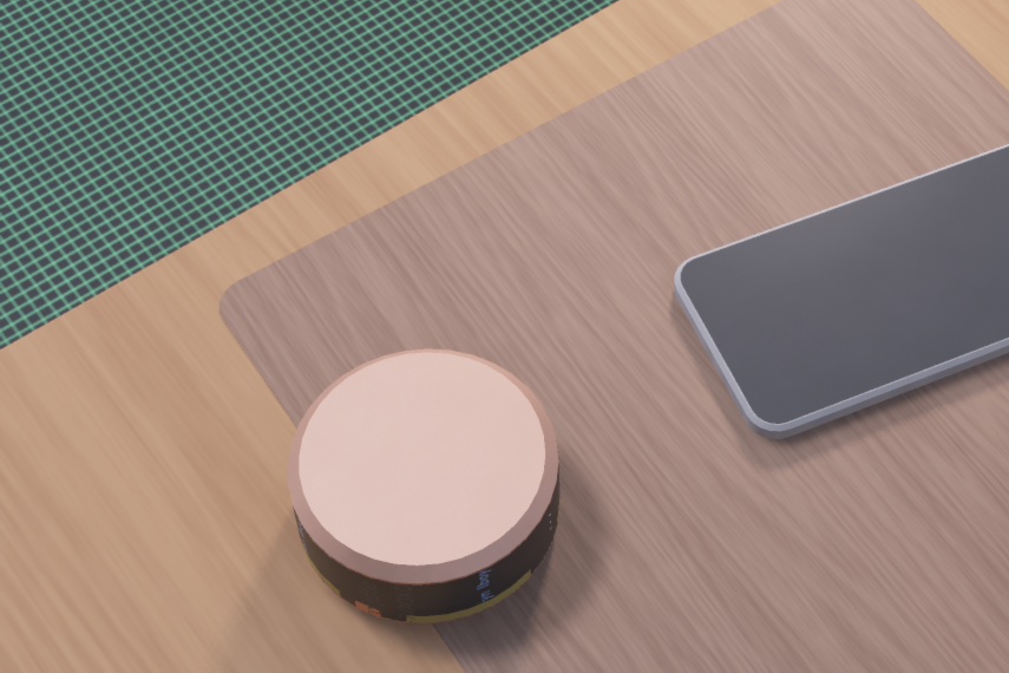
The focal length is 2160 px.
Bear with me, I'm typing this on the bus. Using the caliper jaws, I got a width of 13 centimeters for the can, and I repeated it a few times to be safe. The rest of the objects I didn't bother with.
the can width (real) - 13 centimeters
